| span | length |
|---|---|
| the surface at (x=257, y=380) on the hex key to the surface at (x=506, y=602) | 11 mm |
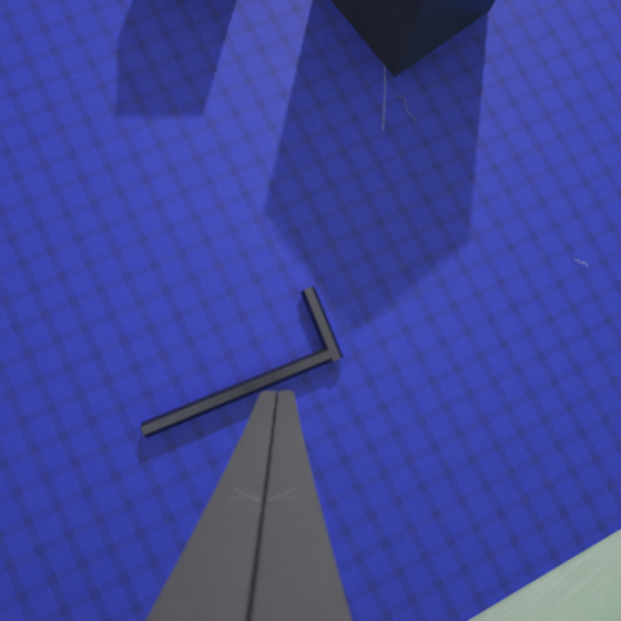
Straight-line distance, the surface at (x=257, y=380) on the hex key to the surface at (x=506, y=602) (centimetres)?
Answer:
About 10.9 cm, going by the photo. Is 11 mm a typo?
